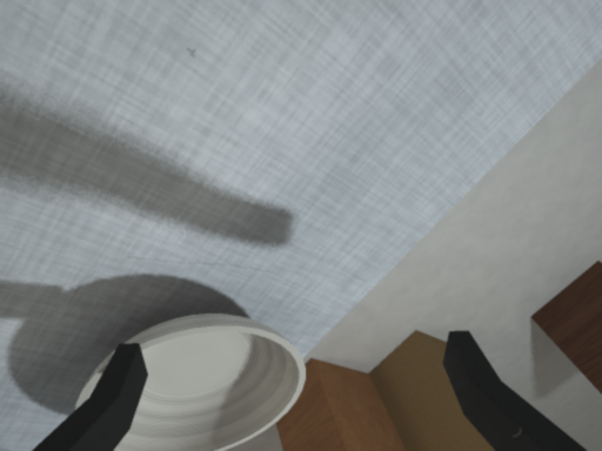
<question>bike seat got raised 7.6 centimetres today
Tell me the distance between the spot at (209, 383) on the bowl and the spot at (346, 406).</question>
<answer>125 centimetres.</answer>
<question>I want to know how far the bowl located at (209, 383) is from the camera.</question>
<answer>20.7 centimetres.</answer>
